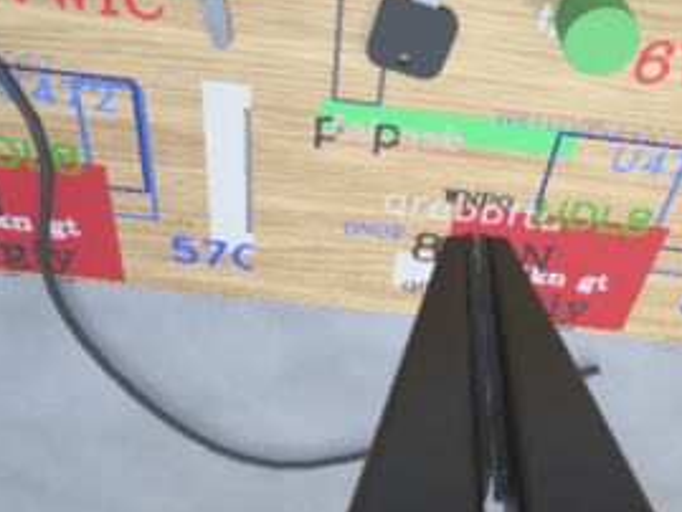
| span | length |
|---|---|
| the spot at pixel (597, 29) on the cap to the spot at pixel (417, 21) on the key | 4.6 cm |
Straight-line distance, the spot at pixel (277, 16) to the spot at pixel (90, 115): 6.8 cm.
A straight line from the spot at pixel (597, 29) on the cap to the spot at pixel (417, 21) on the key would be 4.6 cm long.
